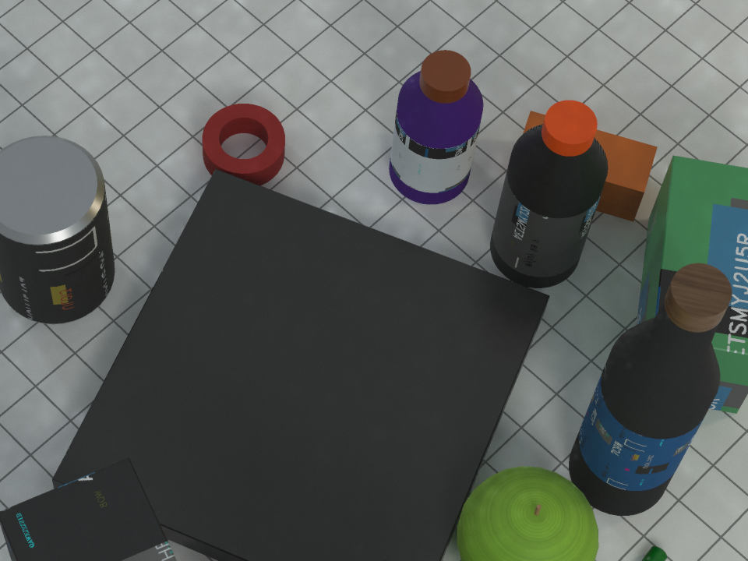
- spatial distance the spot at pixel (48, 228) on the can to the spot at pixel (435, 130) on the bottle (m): 0.246
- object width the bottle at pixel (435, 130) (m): 0.051
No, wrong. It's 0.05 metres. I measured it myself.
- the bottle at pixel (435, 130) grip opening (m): 0.05
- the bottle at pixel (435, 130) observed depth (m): 1.122
